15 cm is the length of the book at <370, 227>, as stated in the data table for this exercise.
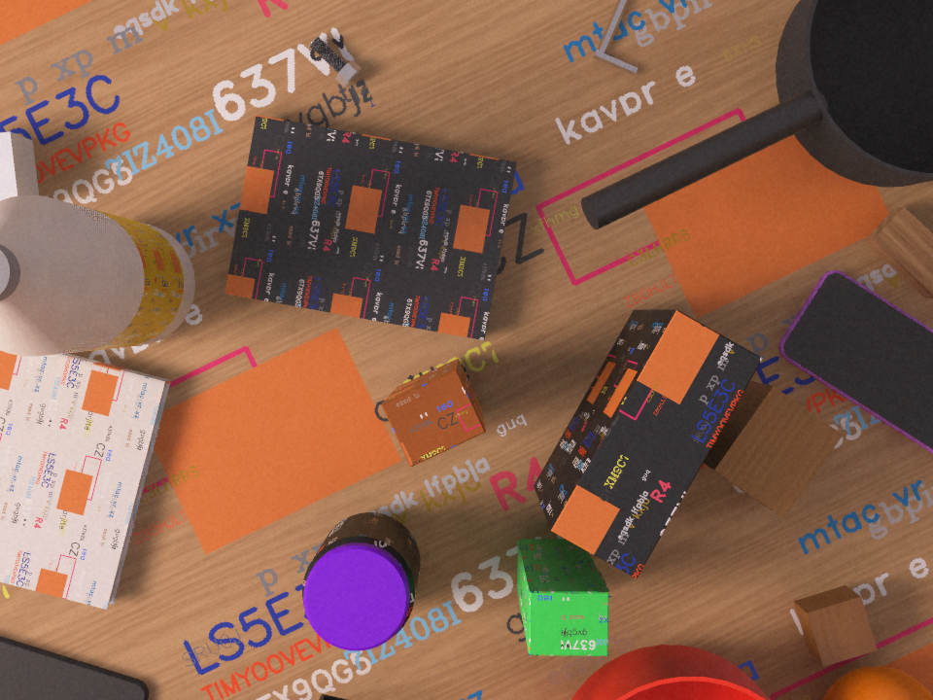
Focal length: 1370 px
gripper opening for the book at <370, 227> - 10 cm
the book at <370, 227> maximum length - 15 cm
